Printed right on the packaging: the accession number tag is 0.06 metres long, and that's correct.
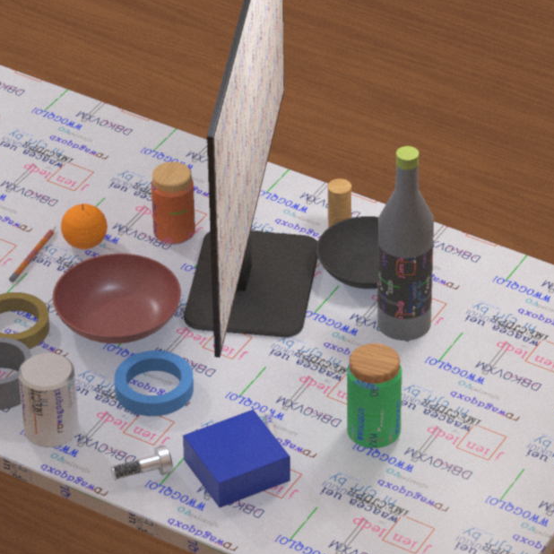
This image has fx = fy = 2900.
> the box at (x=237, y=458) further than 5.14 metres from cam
nope
